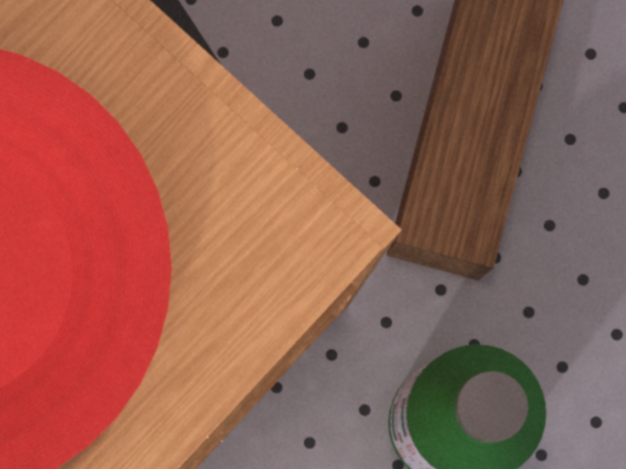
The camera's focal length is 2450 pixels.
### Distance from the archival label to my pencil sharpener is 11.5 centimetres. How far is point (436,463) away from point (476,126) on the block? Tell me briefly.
Around 17.8 centimetres, point to point.

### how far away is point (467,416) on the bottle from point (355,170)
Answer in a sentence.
It comes to 22.8 centimetres.

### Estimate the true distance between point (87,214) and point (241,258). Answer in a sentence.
I get 5.9 centimetres.

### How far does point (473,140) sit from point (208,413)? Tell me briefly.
~32.3 centimetres

